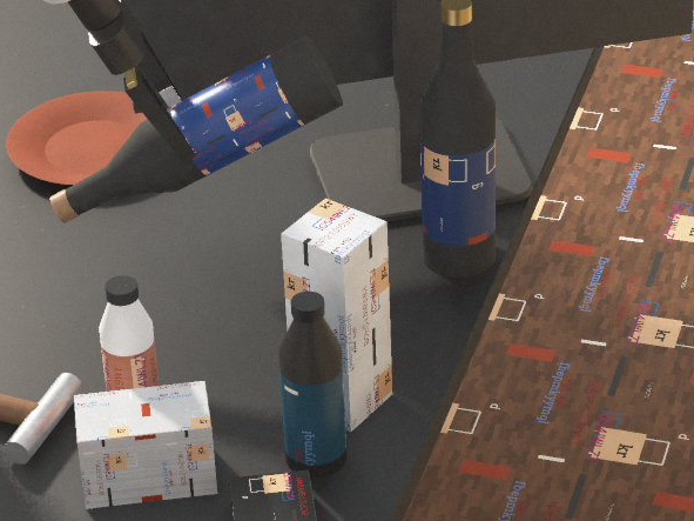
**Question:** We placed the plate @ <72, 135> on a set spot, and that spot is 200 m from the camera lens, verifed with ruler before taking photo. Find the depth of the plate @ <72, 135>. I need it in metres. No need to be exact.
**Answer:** I think there's been a mix-up: it looks like 2.8 m, not 200 m.

